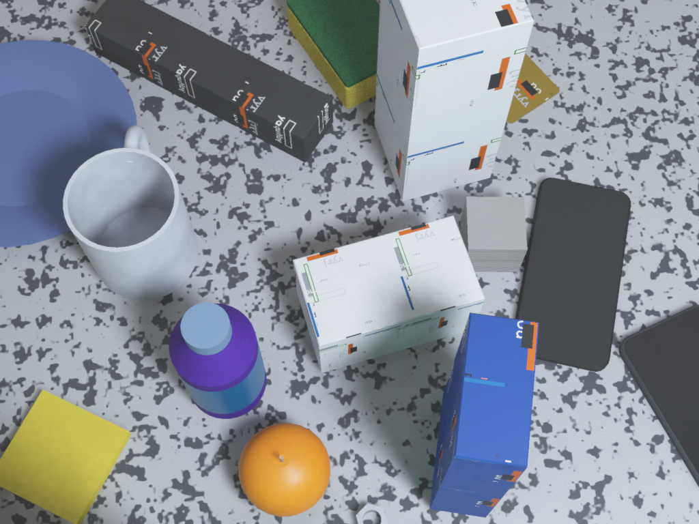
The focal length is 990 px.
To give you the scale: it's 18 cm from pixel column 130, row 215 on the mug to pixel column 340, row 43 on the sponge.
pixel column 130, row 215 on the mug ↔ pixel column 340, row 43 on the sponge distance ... 18 cm
